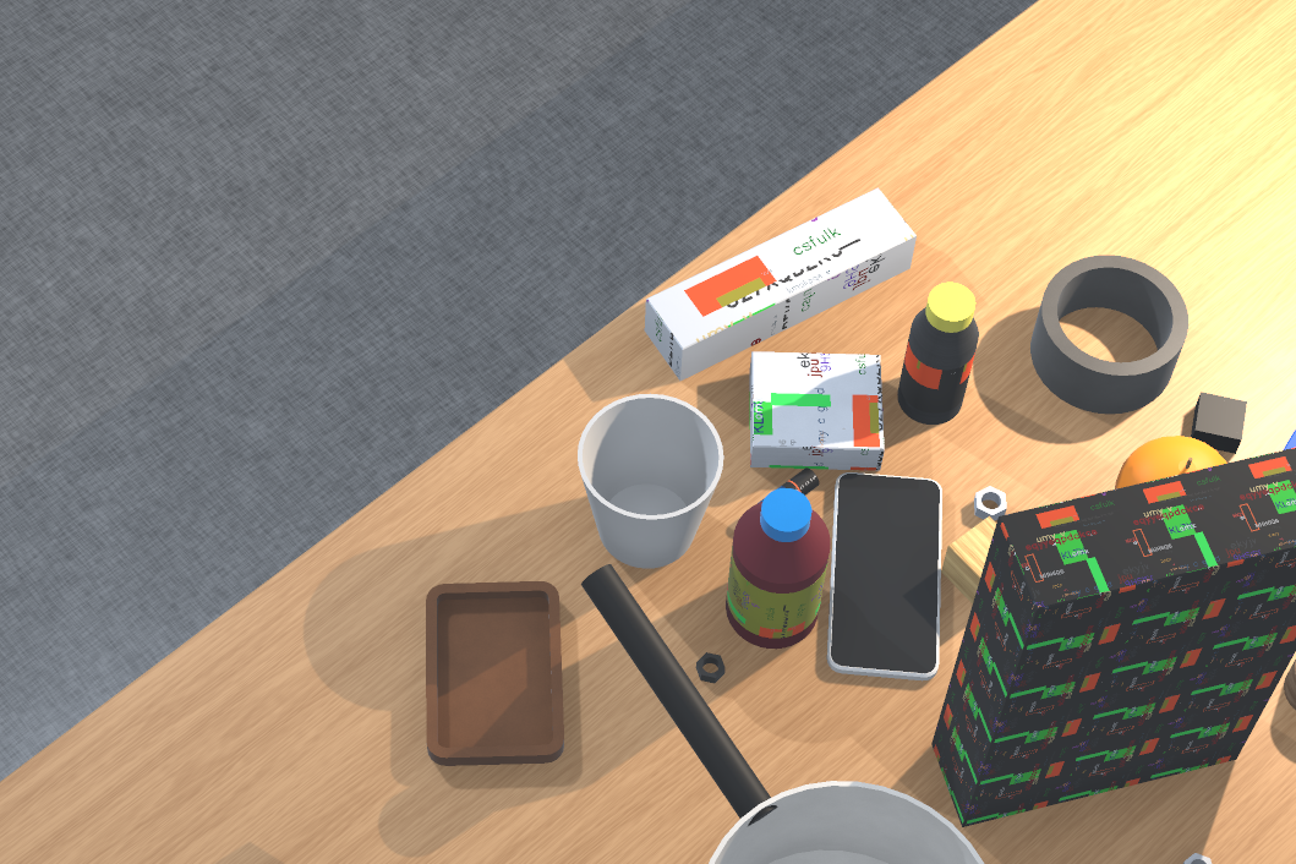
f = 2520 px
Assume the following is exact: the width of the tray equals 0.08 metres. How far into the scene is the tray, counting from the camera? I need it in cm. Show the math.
True size ~ 8.0 cm (from the question)
Endpoints: (425, 675), (560, 671)
Size in pixels = sqrt((560 - 425)**2 + (675 - 671)**2) = 135 px
Depth = focal length * true size / size in pixels = 2520 * 8.0 / 135 = 149.3 cm
